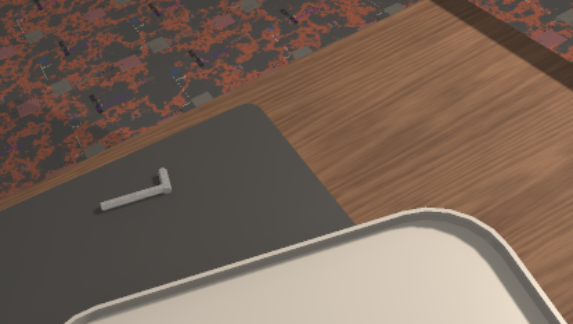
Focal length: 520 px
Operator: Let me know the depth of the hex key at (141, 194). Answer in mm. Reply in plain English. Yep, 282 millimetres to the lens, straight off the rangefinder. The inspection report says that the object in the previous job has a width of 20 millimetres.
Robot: It's 282 mm away.
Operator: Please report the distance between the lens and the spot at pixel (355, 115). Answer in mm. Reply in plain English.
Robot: It's 322 mm away.
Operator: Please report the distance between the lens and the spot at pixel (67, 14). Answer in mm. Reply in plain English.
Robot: The depth is 1633 mm.
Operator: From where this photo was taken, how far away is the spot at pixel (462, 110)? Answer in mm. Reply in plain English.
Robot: It's 319 mm away.
